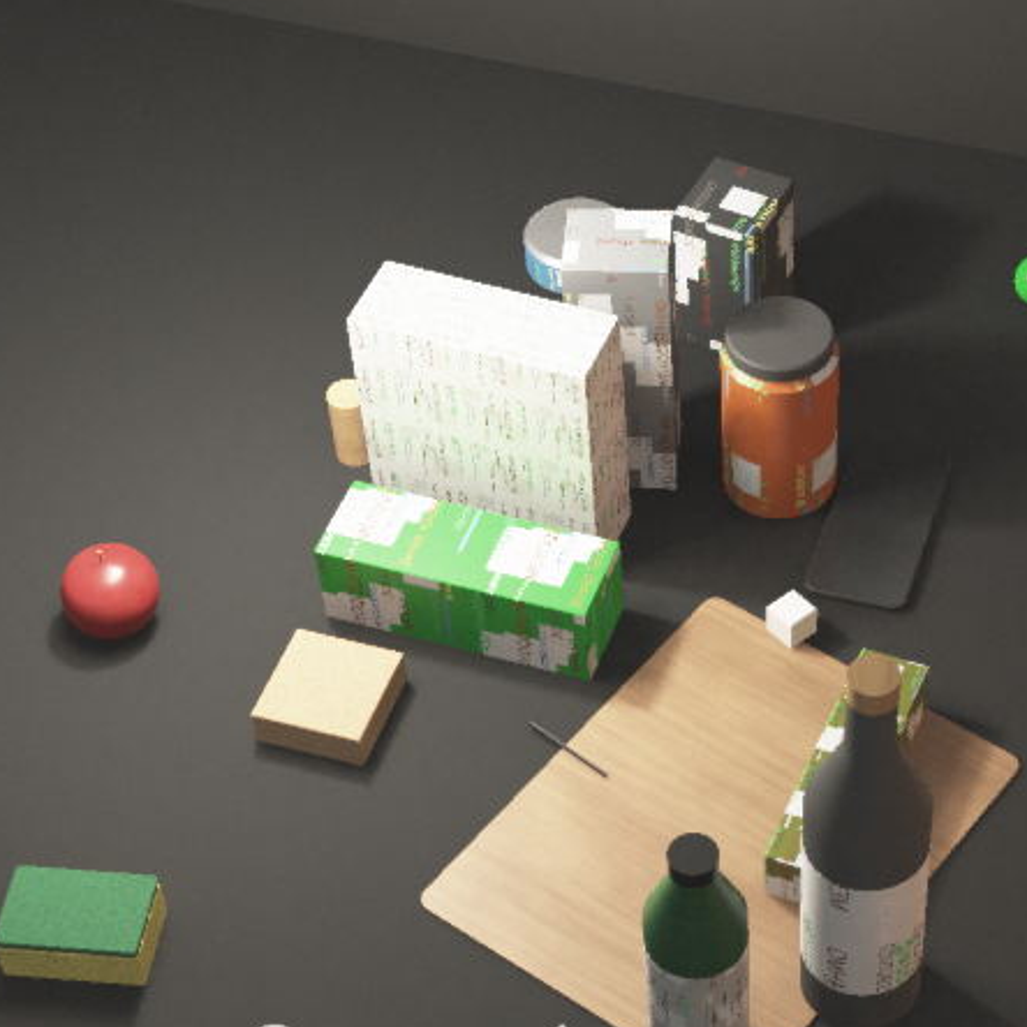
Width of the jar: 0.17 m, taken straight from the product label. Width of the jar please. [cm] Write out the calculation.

Actual size = 17.0 cm (from the question)
No estimate is needed, so the answer is 17.0 cm.
